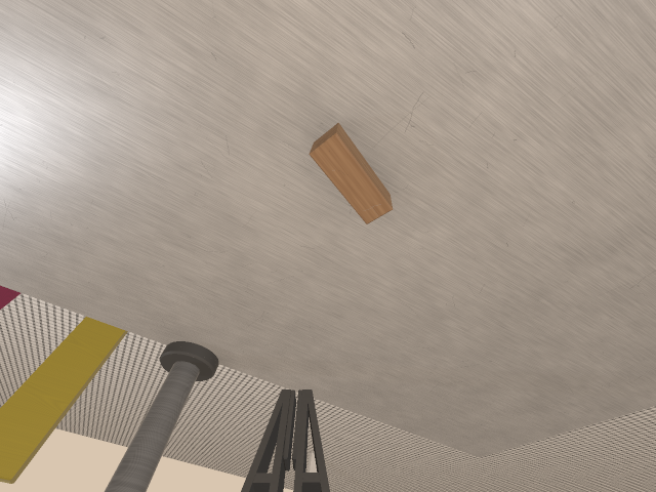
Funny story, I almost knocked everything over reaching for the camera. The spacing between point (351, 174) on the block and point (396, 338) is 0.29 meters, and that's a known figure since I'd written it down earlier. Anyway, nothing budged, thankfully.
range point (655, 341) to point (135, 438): 0.72 meters
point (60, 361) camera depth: 1.25 meters
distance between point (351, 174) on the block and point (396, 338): 0.29 meters
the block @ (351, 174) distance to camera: 0.24 meters
